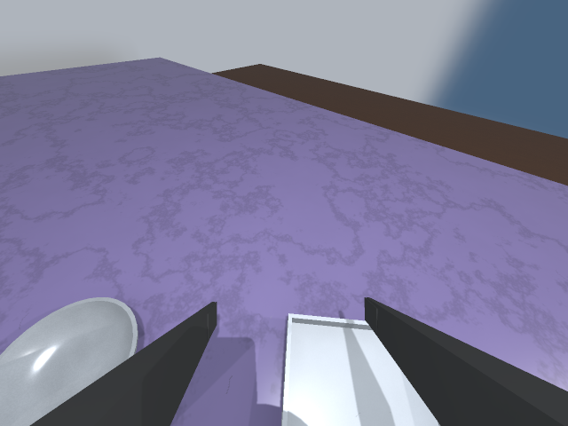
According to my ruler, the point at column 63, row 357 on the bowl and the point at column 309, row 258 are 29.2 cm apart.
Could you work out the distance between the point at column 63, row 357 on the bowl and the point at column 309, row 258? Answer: You said it's 29.2 cm.
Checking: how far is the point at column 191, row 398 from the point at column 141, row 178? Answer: Straight line: 39.2 cm.
